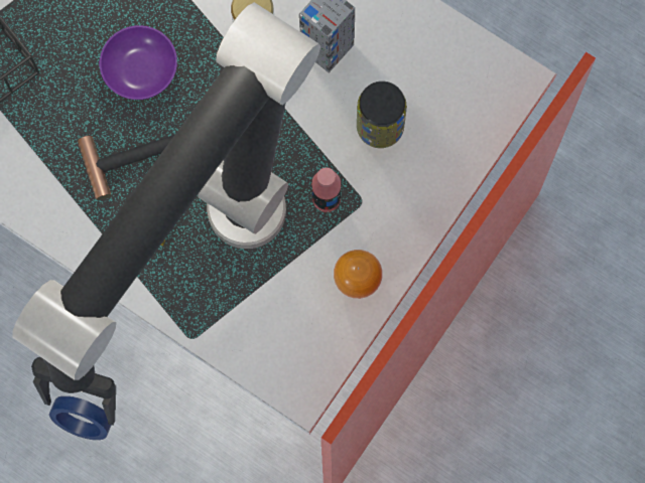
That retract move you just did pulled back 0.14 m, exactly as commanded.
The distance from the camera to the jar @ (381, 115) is 3.09 m.
